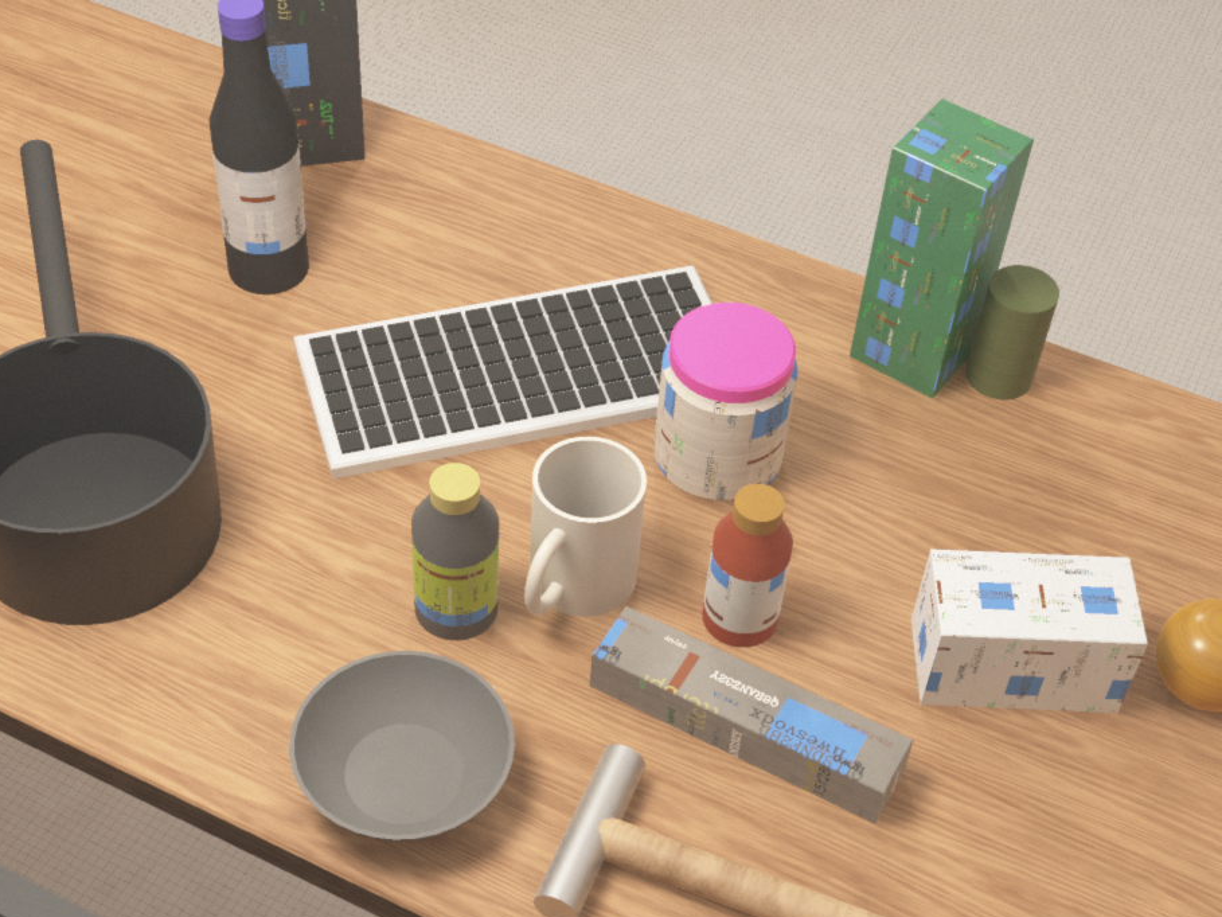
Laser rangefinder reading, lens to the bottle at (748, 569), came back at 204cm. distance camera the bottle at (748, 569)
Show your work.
Distance from the camera ≈ 204.0 cm (as stated)
There's nothing to calculate: the depth is 204.0 cm.
